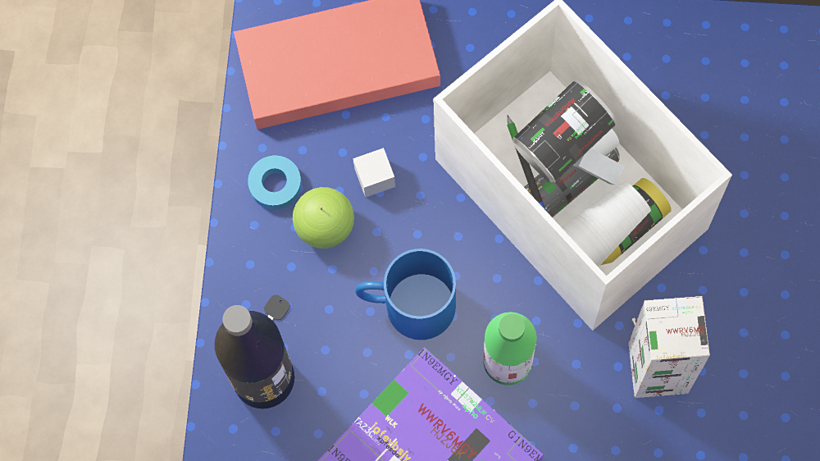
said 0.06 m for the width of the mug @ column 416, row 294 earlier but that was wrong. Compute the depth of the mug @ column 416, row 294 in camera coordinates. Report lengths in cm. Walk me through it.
Physical span ~ 10.0 cm
Edge pixels: (389, 266), (451, 320)
Span in pixels = sqrt((451 - 389)**2 + (320 - 266)**2) = 82 px
Focal length ~ 1830 px
Distance = focal length * physical span / span in pixels = 1830 * 10.0 / 82 = 223.2 cm
